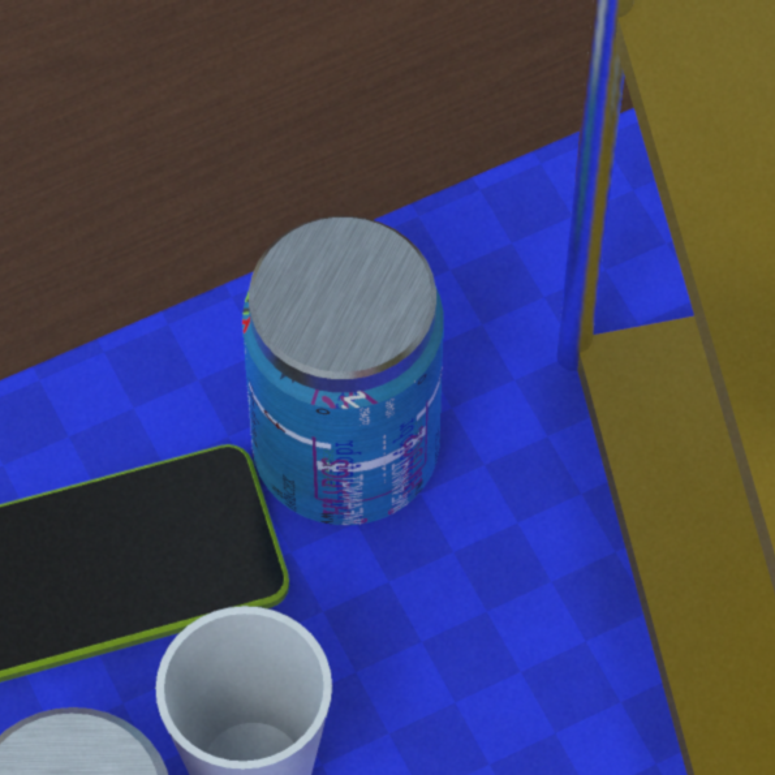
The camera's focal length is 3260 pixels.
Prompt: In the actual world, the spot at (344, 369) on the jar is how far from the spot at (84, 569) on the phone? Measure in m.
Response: 0.16

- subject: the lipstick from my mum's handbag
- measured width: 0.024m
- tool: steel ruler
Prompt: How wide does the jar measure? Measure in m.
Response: 0.07

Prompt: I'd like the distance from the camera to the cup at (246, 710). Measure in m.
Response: 1.29

